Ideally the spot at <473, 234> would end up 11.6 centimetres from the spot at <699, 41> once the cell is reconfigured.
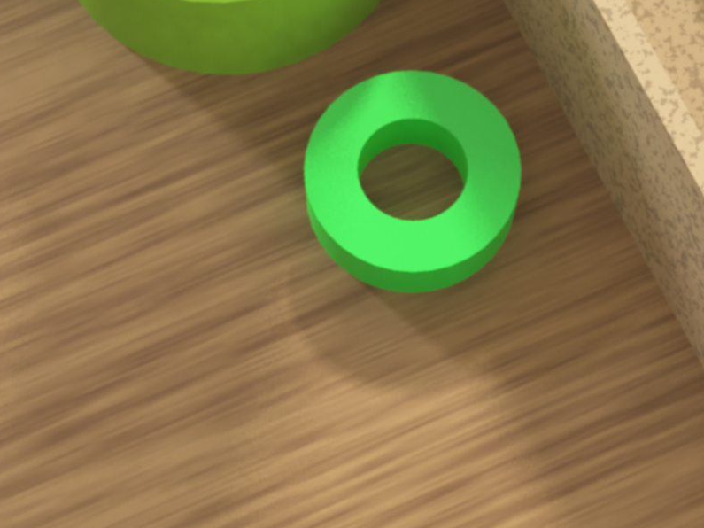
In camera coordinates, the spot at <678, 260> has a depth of 53 centimetres.
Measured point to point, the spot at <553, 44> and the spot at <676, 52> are 4.5 centimetres apart.
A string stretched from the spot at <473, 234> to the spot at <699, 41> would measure 9.9 centimetres.
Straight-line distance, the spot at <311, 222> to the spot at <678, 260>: 10.8 centimetres.
